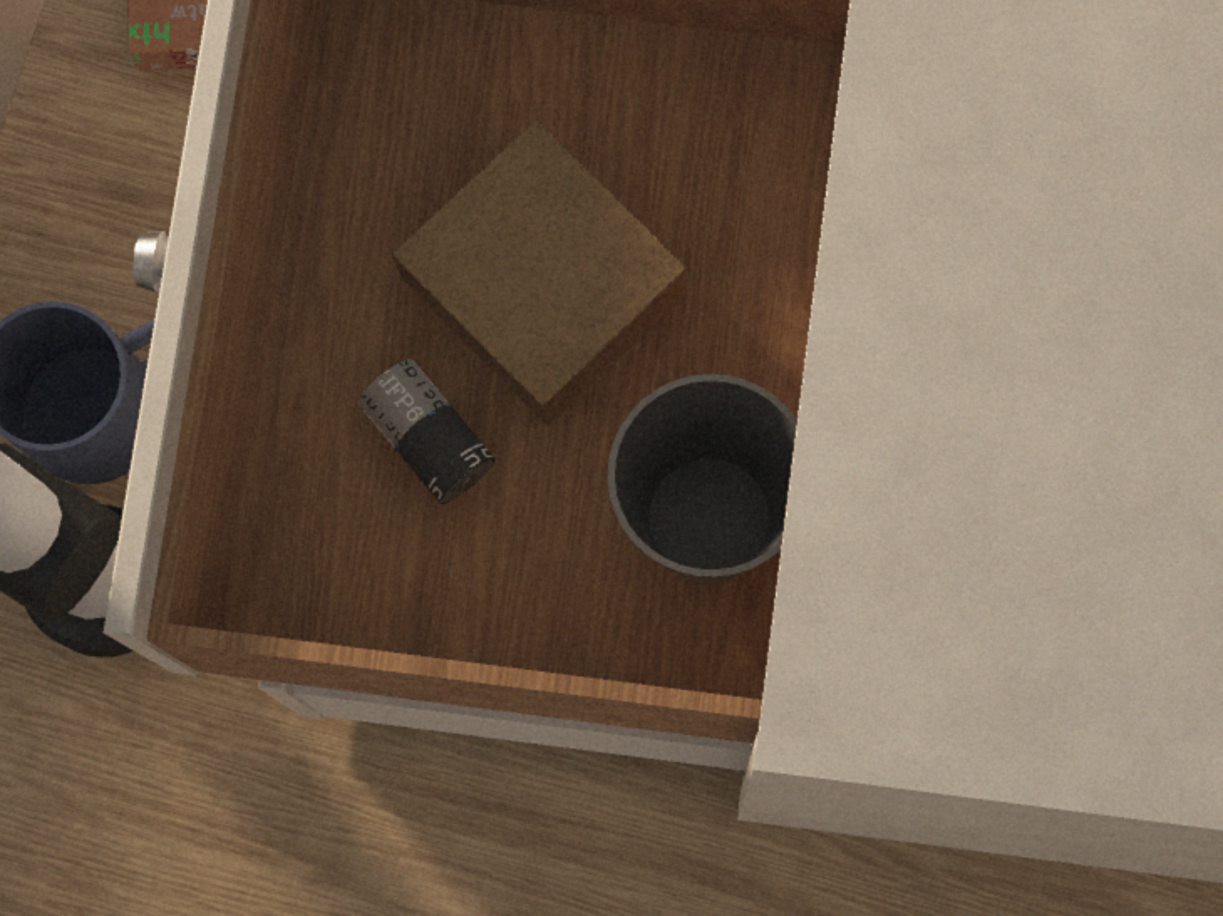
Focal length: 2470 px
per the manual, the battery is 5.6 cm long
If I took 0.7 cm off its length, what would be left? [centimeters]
4.9 cm.
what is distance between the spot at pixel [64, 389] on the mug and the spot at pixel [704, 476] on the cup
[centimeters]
34 cm.
